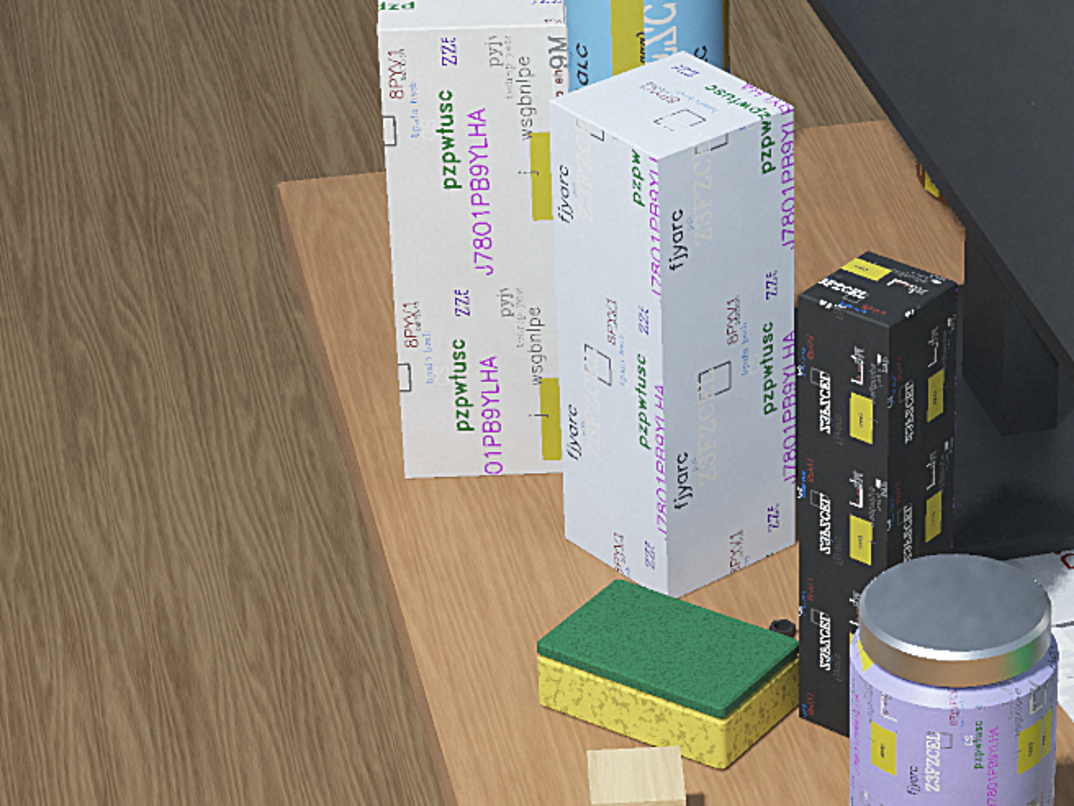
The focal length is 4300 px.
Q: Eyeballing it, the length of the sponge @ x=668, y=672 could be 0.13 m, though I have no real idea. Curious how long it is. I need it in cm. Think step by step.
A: Depth ≈ 167.2 cm
Edge pixels: (551, 631), (784, 714)
Apparent size = √((784 − 551)² + (714 − 631)²) = 247 px
Real size = depth × apparent size / focal length = 167.2 × 247 / 4300 = 9.6 cm
